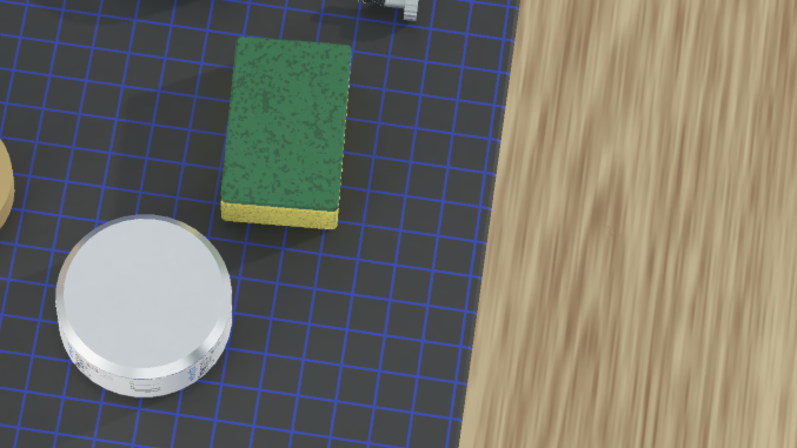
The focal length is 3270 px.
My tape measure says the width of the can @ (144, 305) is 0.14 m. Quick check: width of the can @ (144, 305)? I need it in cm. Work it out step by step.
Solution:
True size = 14.0 cm (your figure)
No estimate is needed, so the answer is 14.0 cm.
